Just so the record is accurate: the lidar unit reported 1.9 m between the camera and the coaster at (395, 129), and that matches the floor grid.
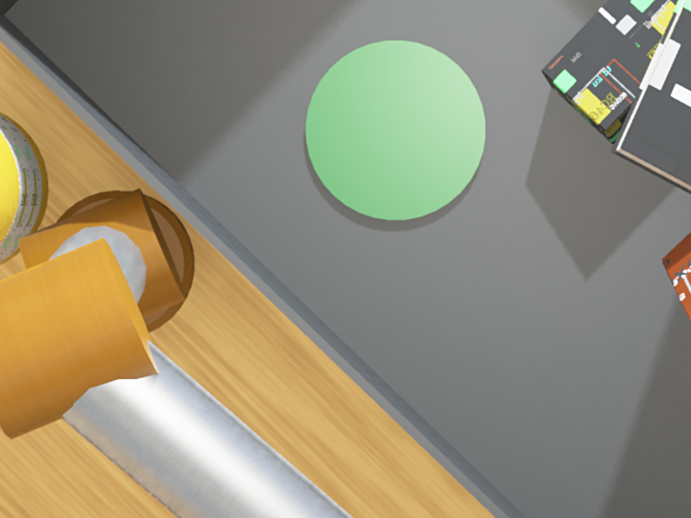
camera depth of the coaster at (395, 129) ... 1.9 m.
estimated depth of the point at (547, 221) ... 1.9 m.
